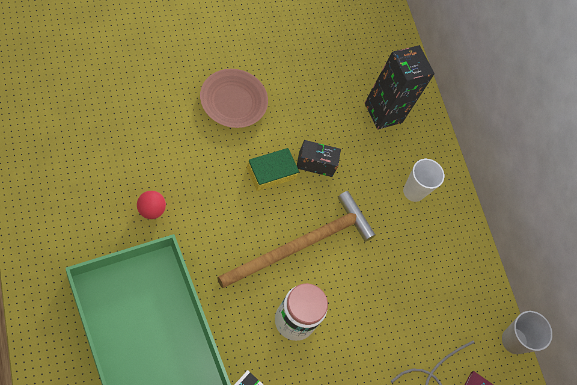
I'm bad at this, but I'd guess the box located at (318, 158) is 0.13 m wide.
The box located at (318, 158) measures 0.09 m across.
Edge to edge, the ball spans 0.06 m.
